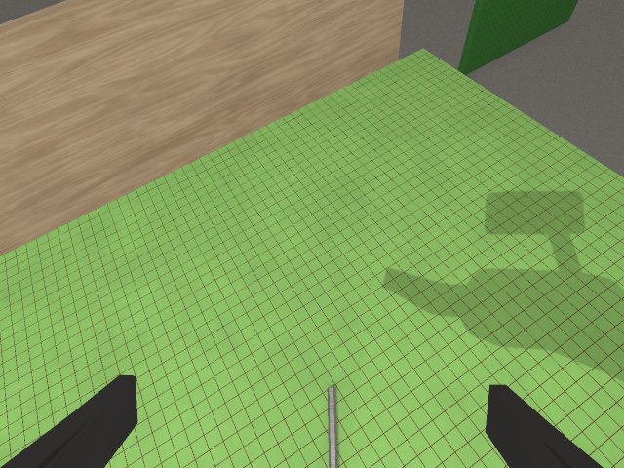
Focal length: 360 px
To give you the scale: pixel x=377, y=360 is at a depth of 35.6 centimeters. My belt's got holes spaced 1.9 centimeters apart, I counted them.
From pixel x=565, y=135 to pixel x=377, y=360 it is 156.7 centimeters.
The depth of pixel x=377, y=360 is 35.6 centimeters.
